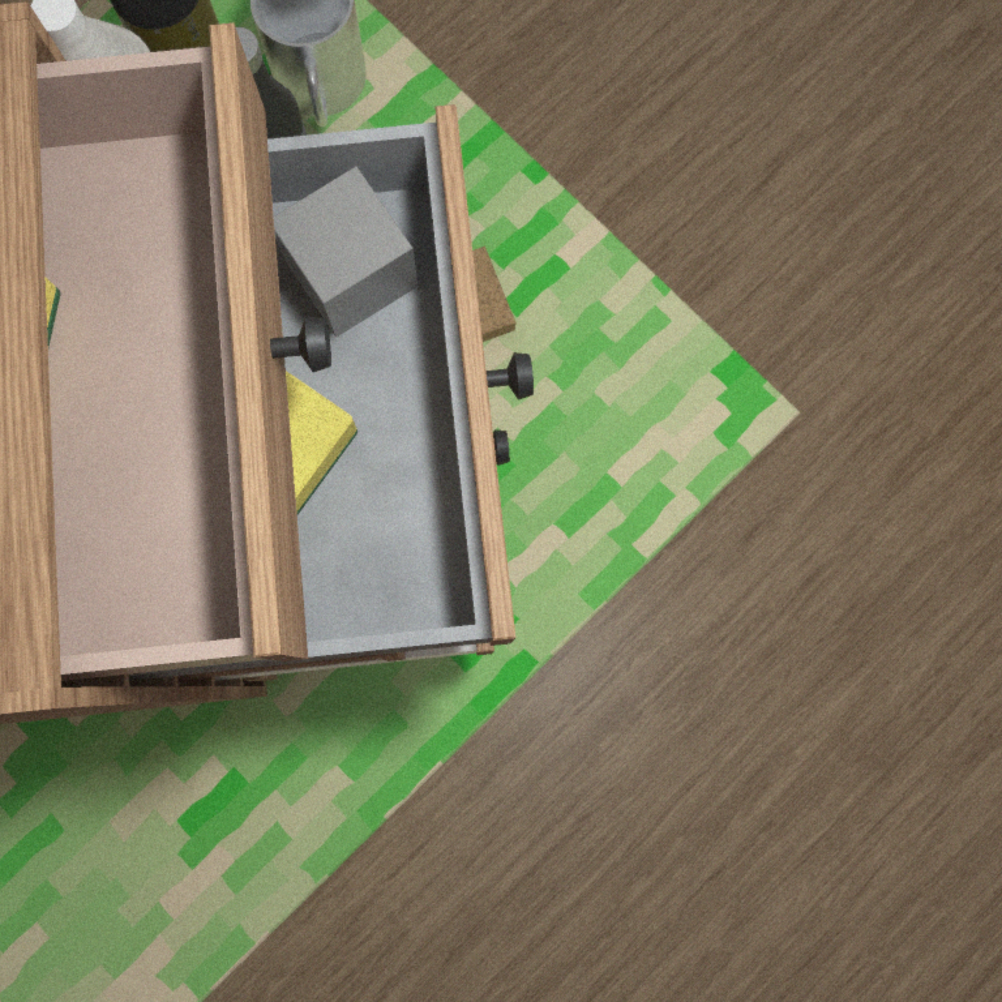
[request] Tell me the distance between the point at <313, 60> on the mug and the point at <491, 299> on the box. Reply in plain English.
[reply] Measured in 3D, the distance from the point at <313, 60> on the mug to the point at <491, 299> on the box is 10 inches.
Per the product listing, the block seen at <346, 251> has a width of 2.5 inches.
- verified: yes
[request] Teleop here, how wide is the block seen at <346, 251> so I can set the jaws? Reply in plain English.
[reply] The true width of the block seen at <346, 251> is 2.5 inches.
